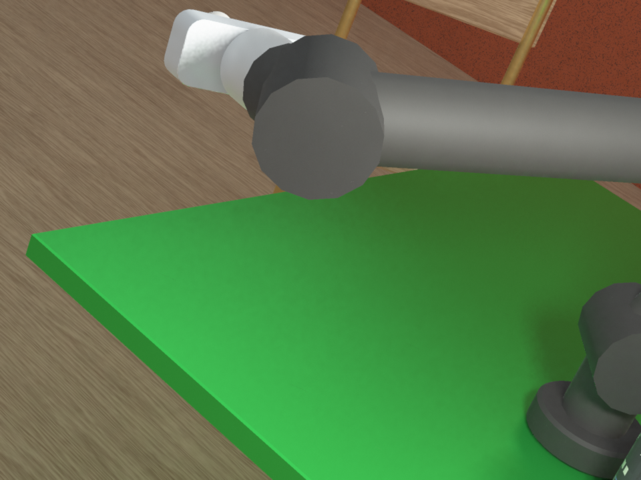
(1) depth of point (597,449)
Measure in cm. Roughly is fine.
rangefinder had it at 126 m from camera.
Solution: About 126 centimetres, going by the photo. Is 126 m a typo?
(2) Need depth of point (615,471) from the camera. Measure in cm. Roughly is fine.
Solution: 128 centimetres.
